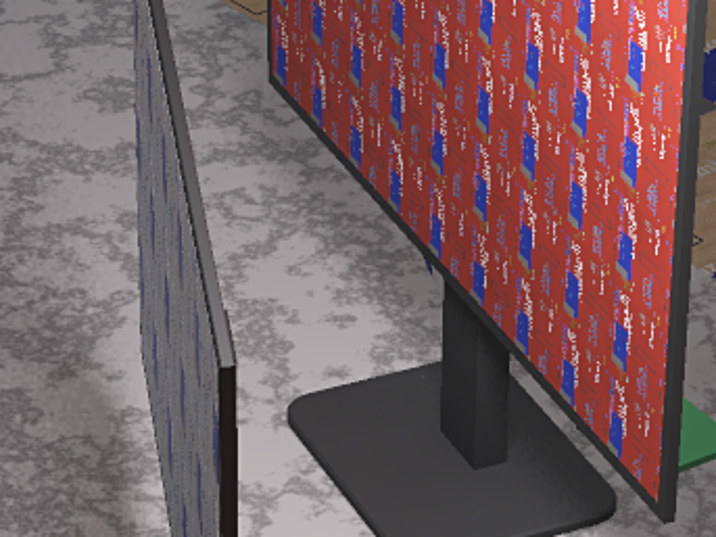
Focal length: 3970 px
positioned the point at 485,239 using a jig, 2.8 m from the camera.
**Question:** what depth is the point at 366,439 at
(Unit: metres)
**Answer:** 2.97

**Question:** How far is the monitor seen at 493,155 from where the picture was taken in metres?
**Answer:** 2.76

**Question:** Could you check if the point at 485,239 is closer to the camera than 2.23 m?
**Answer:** No.

